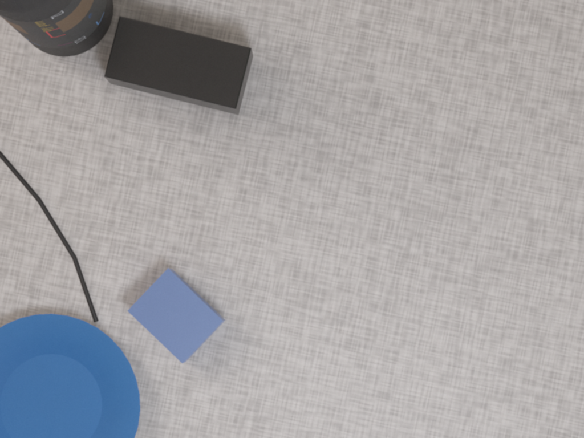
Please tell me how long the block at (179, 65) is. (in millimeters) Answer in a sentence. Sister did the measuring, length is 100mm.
Along its longest axis, the block at (179, 65) measures 100mm.

